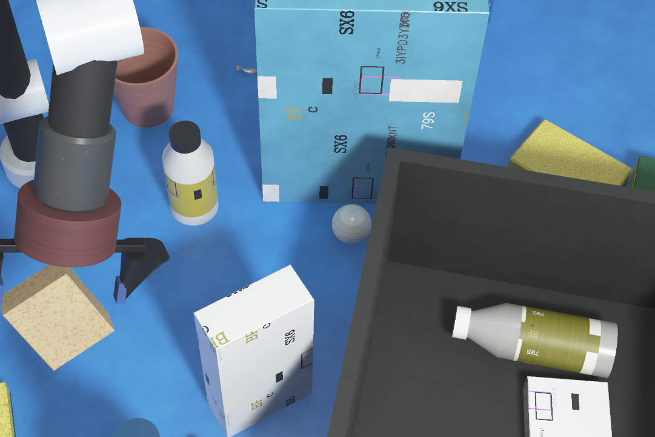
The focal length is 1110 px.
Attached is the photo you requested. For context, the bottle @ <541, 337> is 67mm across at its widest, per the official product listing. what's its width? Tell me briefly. 67mm wide.
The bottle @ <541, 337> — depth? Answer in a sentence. The camera is 1338mm from the bottle @ <541, 337>.
